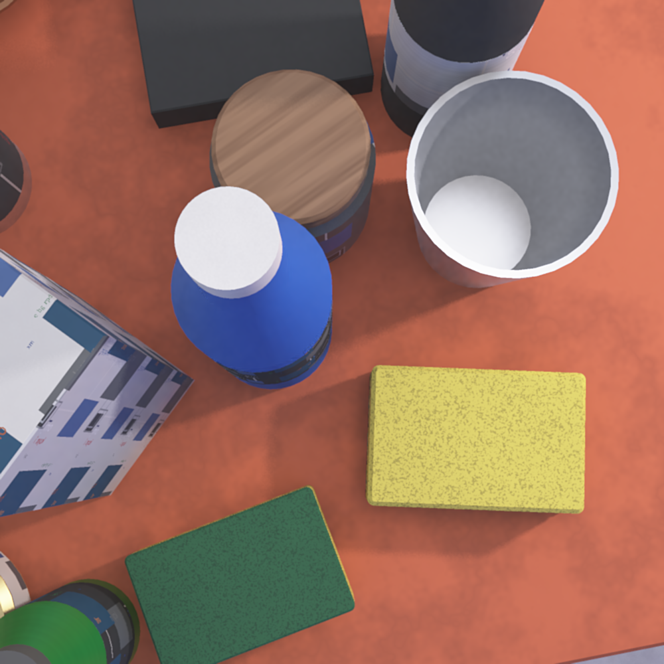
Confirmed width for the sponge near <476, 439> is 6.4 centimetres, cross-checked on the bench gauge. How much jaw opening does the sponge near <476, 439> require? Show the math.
Physical span ≈ 6.4 cm, as given
There's nothing to calculate: the width is 6.4 cm.
